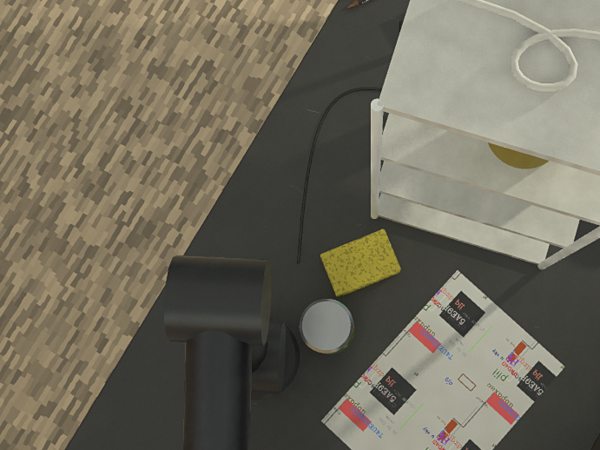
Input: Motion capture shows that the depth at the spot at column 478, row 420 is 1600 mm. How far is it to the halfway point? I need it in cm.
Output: That would be 80 centimetres.
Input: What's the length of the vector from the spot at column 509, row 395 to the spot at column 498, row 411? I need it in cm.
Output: 3.2 centimetres
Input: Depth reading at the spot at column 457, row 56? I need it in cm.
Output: 96.2 centimetres.
